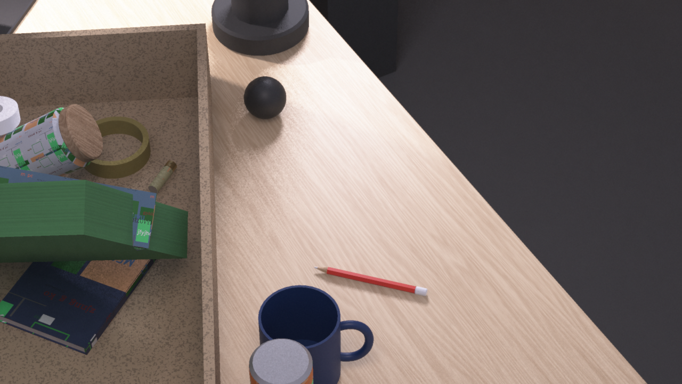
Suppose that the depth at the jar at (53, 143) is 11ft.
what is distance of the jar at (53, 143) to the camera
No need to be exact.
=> The jar at (53, 143) sits 11ft from the camera.
